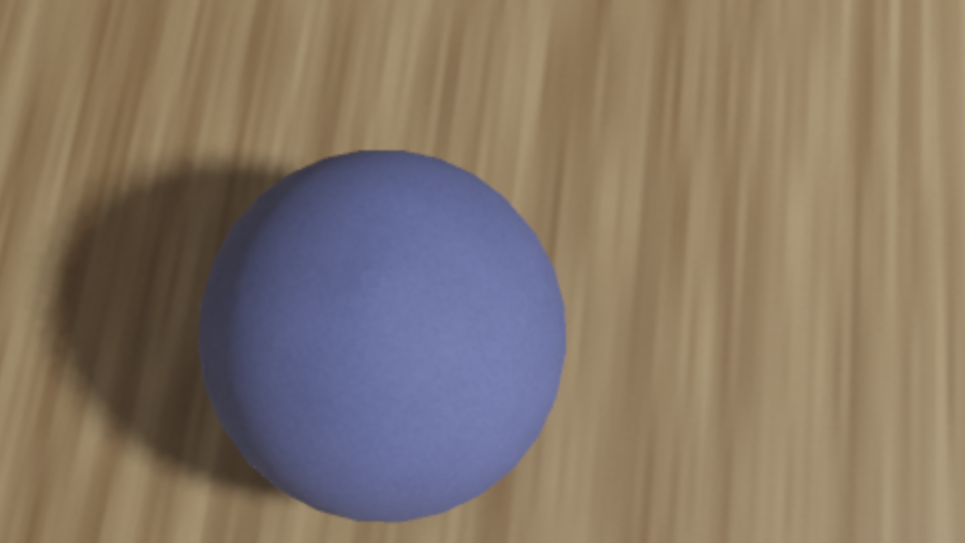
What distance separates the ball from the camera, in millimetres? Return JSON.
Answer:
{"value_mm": 202}
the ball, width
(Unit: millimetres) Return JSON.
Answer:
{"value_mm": 54}
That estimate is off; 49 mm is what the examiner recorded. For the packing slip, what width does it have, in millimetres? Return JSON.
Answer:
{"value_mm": 49}
